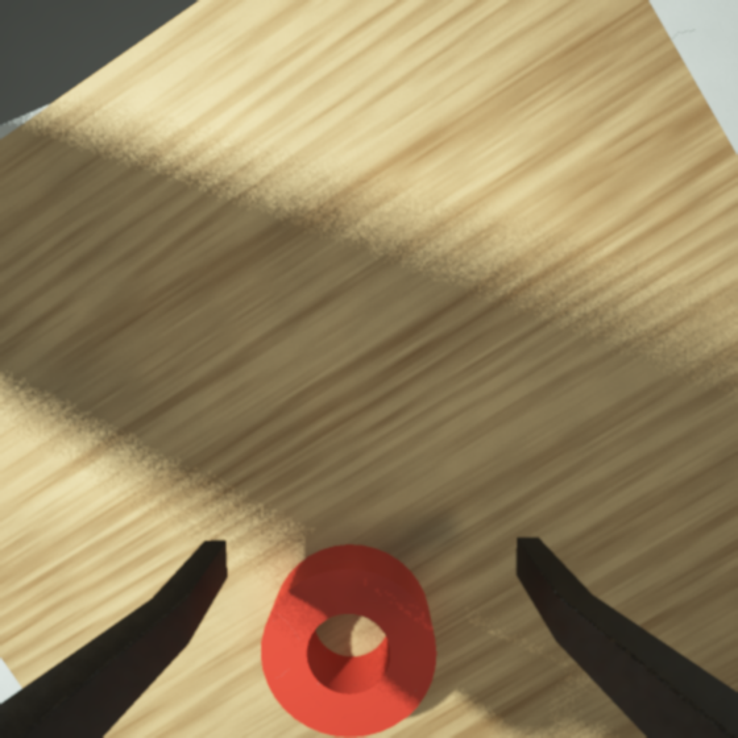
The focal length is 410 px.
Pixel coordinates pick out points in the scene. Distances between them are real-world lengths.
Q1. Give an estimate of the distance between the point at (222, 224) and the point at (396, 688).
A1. 19 centimetres.

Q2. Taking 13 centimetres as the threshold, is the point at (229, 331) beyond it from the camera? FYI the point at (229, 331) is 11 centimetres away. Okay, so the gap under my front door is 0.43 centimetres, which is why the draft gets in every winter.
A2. No.

